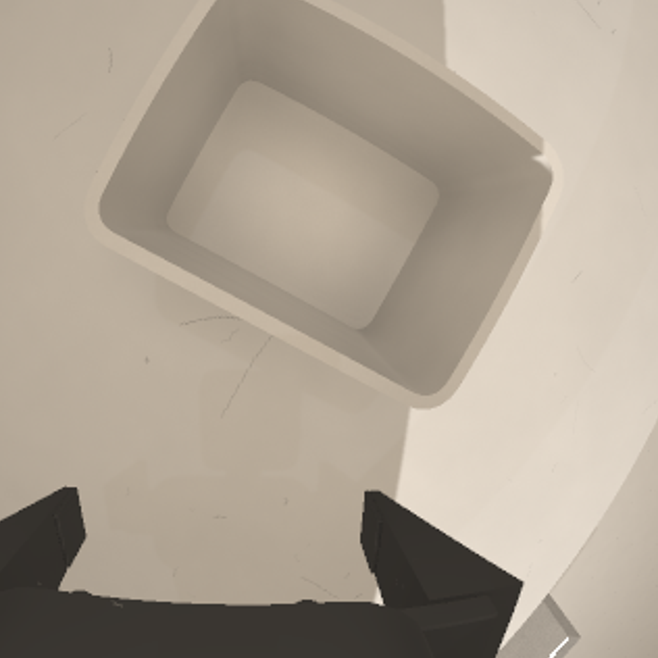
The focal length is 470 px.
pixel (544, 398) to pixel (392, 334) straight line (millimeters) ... 106
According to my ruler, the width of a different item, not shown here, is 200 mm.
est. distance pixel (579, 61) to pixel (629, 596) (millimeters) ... 2340
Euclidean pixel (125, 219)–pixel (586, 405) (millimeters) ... 229
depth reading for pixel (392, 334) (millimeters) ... 163
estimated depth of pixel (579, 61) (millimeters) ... 185
